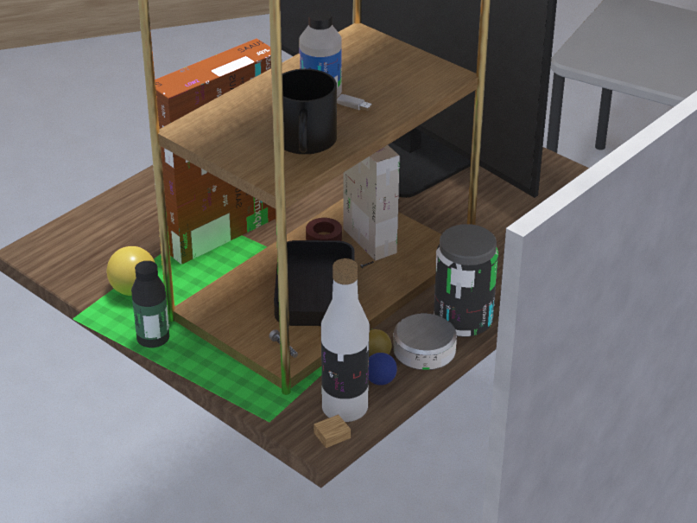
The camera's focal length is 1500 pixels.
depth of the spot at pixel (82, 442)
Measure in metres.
3.19 meters
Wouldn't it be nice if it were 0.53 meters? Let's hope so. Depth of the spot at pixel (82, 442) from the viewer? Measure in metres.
3.19 meters
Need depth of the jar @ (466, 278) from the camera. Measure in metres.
2 meters
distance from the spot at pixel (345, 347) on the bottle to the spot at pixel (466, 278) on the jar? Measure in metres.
0.23 meters
